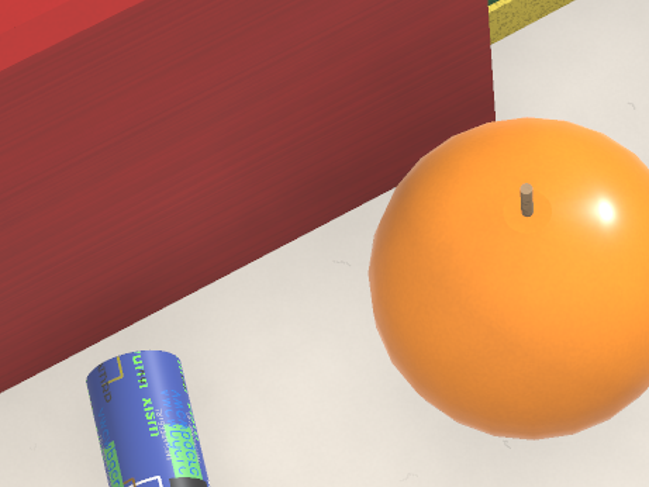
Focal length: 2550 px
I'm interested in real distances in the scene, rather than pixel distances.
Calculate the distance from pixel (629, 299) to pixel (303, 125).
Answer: about 8.2 cm
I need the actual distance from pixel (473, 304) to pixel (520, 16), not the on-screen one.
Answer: about 11 cm
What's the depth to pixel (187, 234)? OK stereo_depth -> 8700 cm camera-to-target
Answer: 8700 cm can't be right. It looks like about 56.1 cm.
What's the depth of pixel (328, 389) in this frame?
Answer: about 57.1 cm
